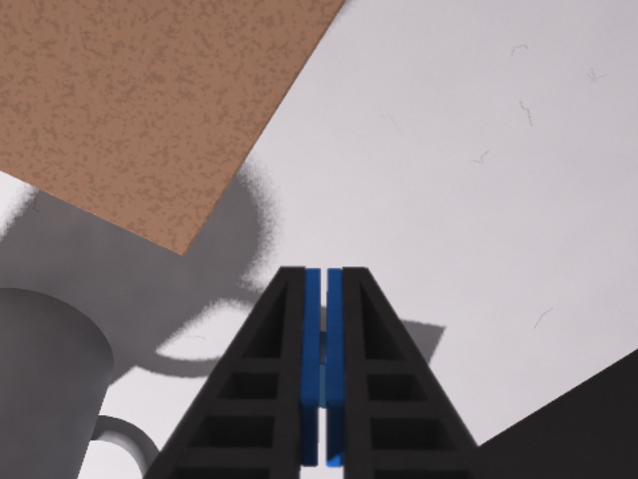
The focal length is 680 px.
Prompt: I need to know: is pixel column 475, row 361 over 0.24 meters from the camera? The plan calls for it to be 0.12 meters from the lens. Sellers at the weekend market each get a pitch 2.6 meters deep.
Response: yes

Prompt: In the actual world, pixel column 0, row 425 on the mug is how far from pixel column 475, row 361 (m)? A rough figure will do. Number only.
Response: 0.19

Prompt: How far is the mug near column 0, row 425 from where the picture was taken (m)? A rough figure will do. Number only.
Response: 0.22

